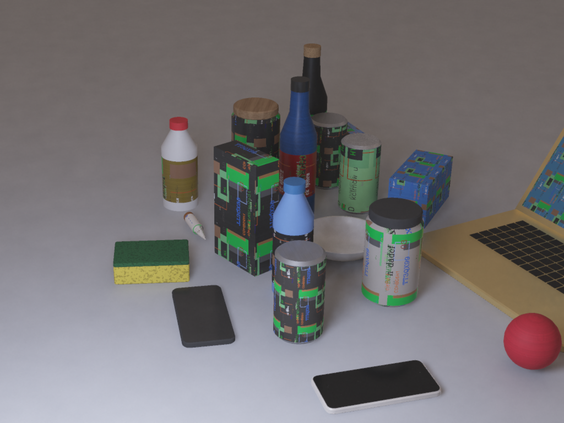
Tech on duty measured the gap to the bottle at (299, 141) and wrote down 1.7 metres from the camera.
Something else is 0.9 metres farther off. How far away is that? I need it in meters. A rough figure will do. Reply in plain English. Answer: That would be 2.6 metres.
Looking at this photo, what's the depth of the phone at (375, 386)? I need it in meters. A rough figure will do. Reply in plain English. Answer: The z-distance from the camera to the phone at (375, 386) is 1.3 metres.
